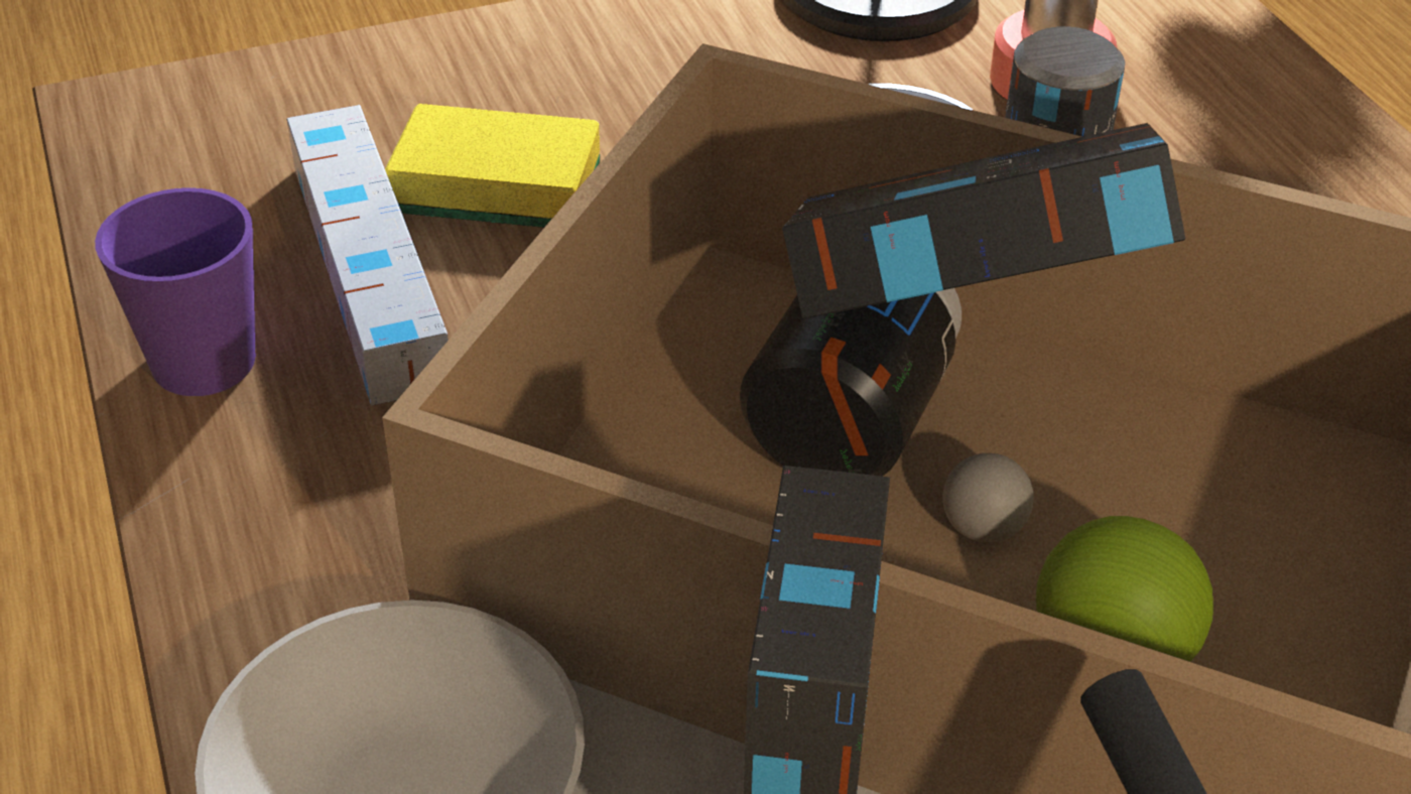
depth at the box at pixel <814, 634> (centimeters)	57
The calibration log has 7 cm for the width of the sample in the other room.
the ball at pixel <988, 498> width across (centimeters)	4
